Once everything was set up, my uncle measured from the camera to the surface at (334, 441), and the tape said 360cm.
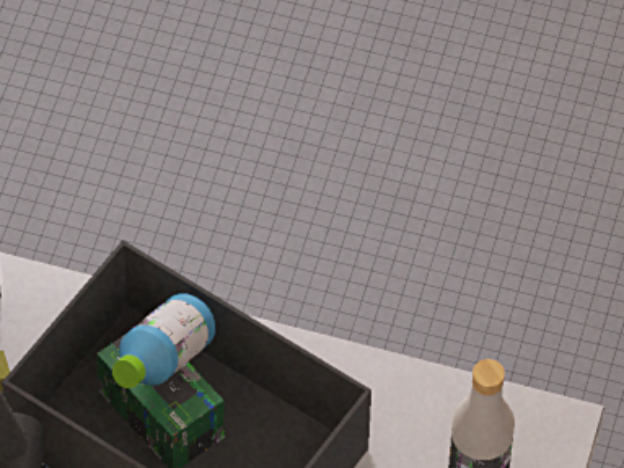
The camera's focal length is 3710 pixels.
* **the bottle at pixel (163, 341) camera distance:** 360cm.
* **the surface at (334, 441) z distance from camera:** 360cm.
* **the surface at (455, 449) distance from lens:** 360cm.
